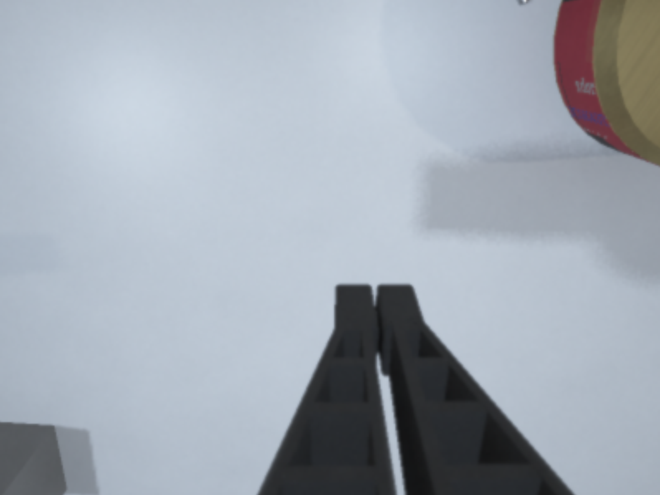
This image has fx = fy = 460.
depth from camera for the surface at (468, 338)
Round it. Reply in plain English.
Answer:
It's roughly 8 inches from the lens.
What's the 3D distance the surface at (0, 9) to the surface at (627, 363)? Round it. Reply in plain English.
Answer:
Just about 11 inches.
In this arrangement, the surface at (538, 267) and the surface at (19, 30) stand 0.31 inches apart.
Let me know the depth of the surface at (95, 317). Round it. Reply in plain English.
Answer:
That's 8 inches.
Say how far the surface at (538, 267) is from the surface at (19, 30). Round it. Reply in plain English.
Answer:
That 0.31 inches doesn't fit this picture. I'd estimate 8 inches.
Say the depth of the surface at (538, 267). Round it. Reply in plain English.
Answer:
The camera is 7 inches from the surface at (538, 267).
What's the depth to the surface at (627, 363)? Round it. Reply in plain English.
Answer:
The depth is 8 inches.
